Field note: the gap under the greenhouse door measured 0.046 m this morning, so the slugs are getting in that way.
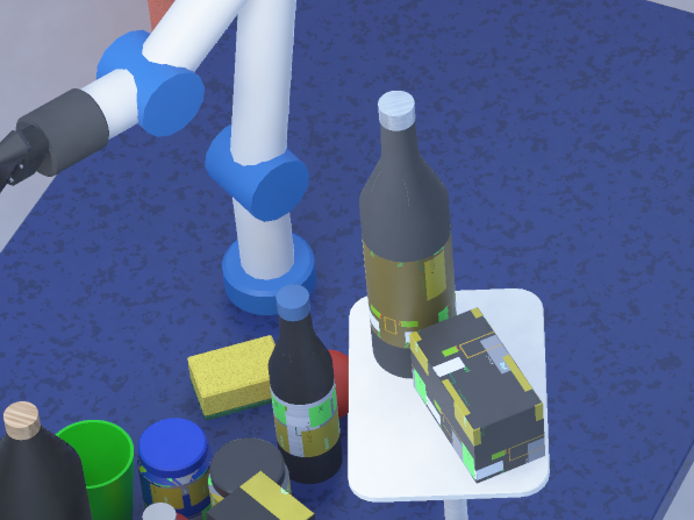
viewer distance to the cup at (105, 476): 3.51 m
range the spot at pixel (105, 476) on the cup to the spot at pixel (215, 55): 0.61 m
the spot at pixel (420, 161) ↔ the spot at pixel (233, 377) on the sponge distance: 0.54 m
